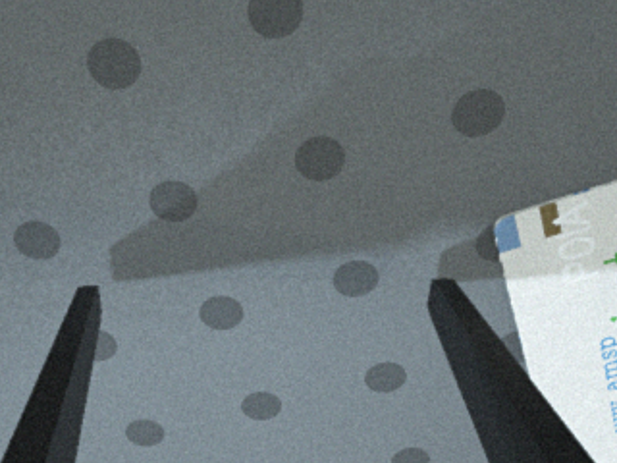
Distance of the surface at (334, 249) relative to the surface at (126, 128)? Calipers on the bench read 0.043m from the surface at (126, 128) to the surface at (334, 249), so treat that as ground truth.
0.043m
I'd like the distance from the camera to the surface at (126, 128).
approx. 0.1m
